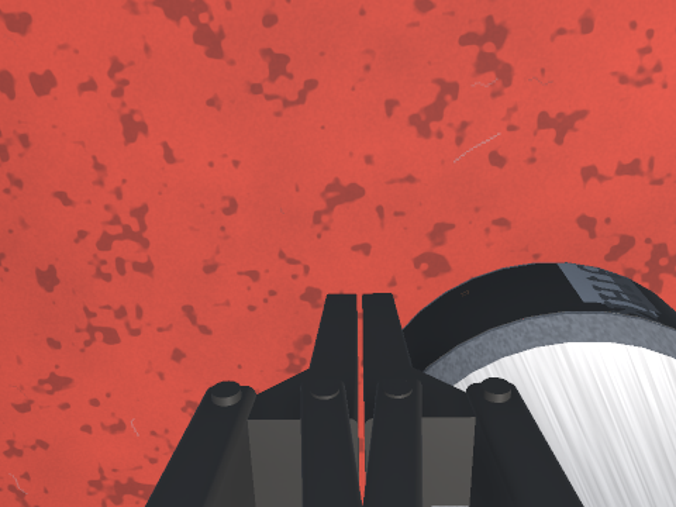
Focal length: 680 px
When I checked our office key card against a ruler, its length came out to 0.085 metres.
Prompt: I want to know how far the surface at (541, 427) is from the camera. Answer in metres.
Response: 0.136 metres.

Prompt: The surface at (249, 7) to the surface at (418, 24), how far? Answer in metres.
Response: 0.036 metres.

